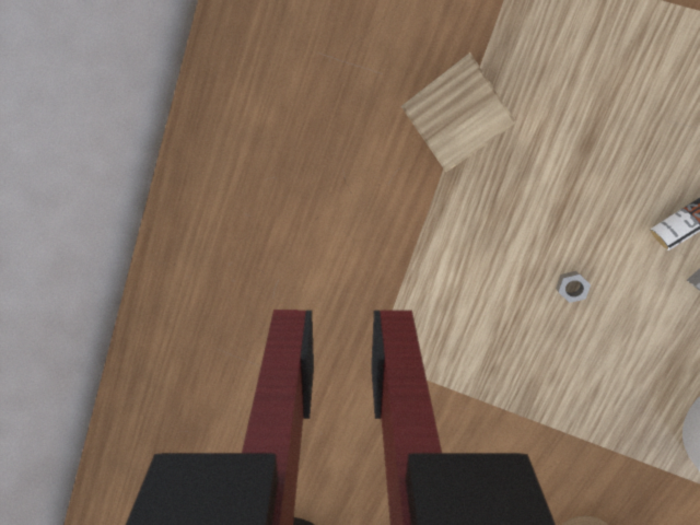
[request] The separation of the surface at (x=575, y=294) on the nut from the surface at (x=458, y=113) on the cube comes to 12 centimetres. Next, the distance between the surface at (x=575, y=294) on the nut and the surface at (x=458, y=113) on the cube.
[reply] 12 centimetres.
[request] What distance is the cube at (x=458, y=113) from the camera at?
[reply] 21.6 centimetres.
